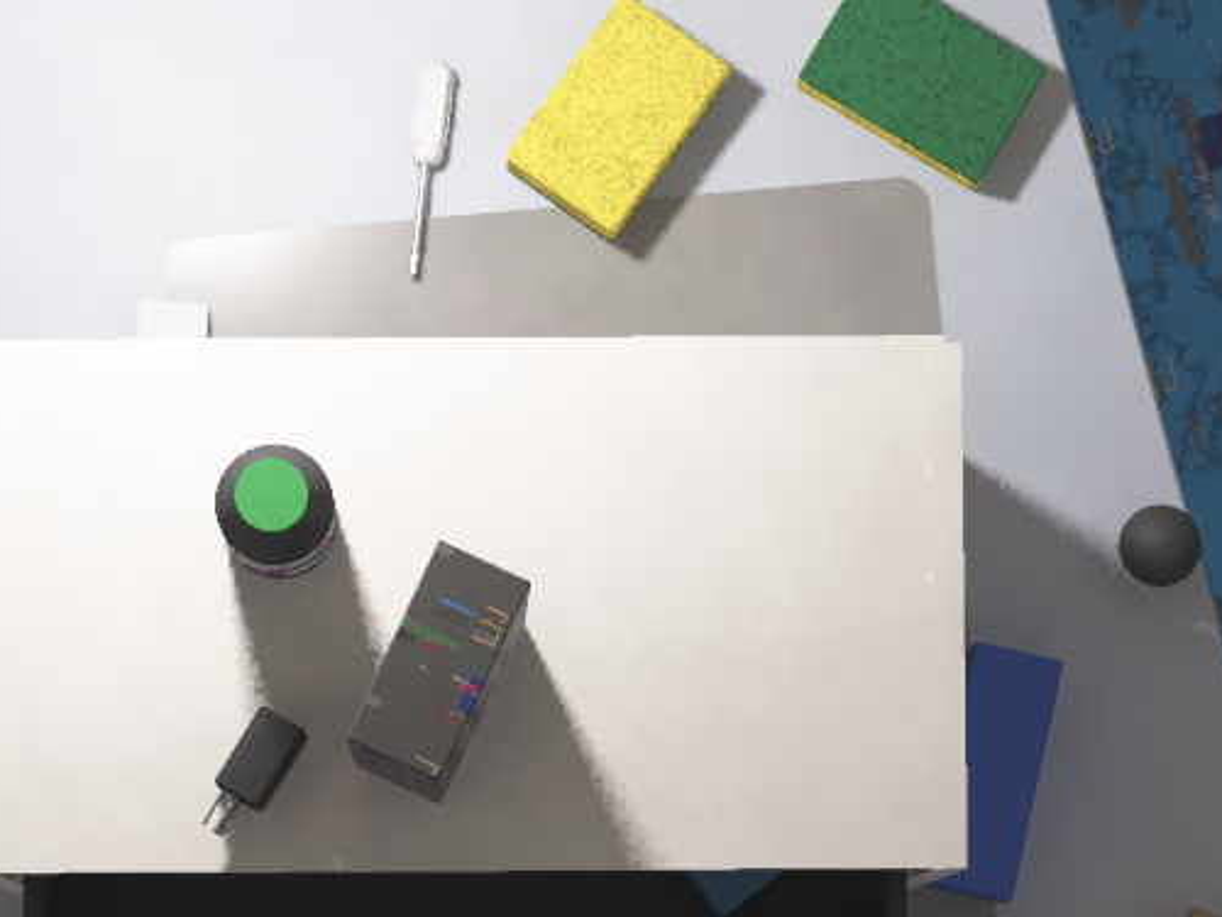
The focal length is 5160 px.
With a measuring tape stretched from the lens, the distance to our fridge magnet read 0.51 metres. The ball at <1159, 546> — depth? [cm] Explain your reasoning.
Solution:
Physical span ~ 3.8 cm
Endpoints: (1131, 574), (1188, 517)
Span in pixels = sqrt((1188 - 1131)**2 + (574 - 517)**2) = 81 px
Depth = focal length * physical span / span in pixels = 5160 * 3.8 / 81 = 242.1 cm
